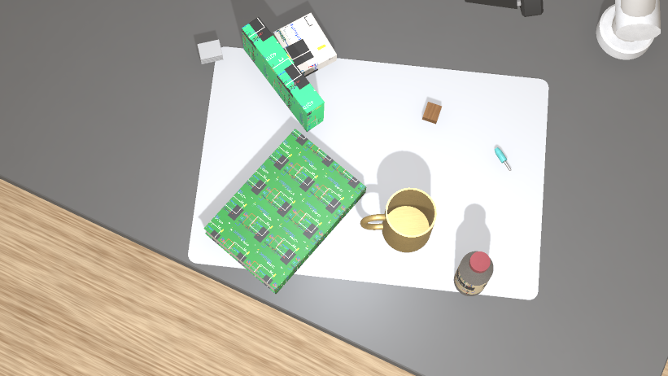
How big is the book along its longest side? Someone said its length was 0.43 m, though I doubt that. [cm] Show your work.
Depth ≈ 213.5 cm
Endpoints: (239, 262), (331, 157)
Size in the image = sqrt((331 - 239)^2 + (262 - 157)^2) = 140 px
Focal length ≈ 1360 px
True size = depth * size in the image / focal length = 213.5 * 140 / 1360 = 22.0 cm
